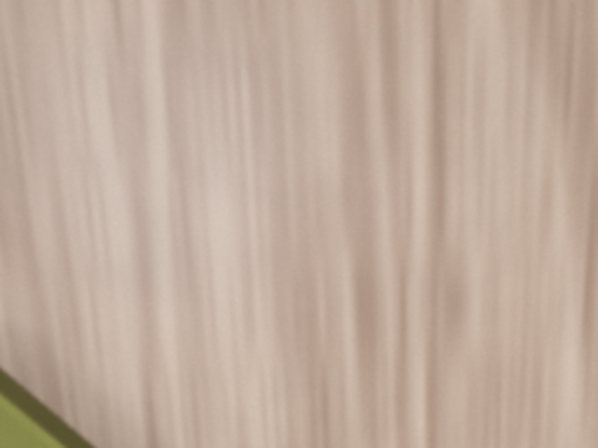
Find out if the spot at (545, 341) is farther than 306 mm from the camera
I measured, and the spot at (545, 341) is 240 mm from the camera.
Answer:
no
